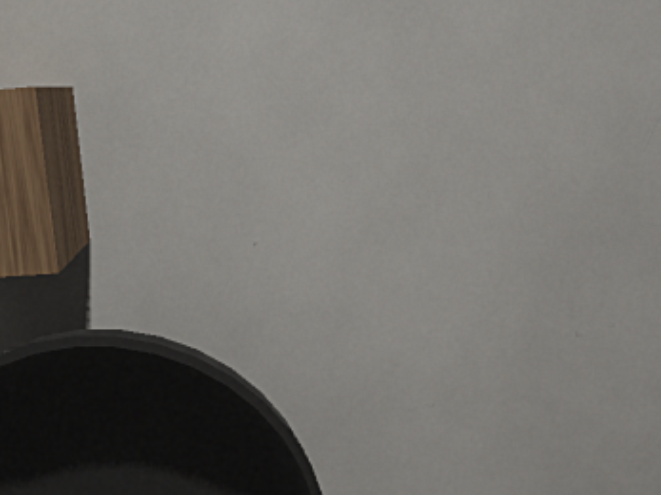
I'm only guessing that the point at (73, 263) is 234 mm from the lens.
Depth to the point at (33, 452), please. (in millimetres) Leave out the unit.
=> 262
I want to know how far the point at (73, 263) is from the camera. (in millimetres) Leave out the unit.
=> 256
